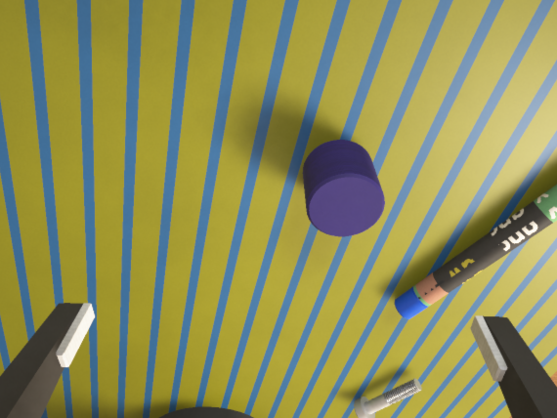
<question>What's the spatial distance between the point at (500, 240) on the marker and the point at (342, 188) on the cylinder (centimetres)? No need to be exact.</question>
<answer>approx. 9cm</answer>
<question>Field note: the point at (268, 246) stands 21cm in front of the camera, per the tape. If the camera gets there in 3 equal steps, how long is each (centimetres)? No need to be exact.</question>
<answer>7cm</answer>
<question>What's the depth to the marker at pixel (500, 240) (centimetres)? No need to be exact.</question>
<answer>approx. 20cm</answer>
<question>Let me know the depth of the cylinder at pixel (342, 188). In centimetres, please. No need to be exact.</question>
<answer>approx. 16cm</answer>
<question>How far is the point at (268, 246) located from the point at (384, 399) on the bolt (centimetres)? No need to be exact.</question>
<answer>approx. 14cm</answer>
